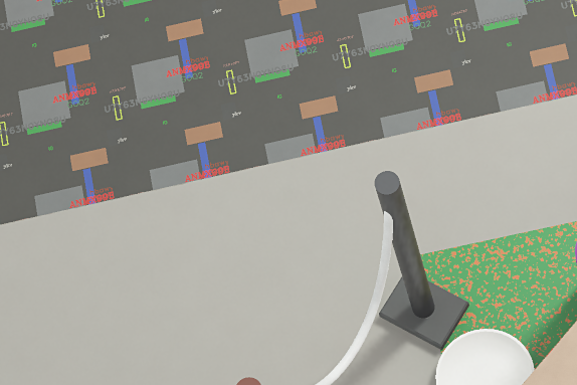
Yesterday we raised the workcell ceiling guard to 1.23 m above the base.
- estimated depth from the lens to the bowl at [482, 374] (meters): 3.05
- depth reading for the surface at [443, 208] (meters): 3.14
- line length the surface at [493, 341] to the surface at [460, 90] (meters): 1.09
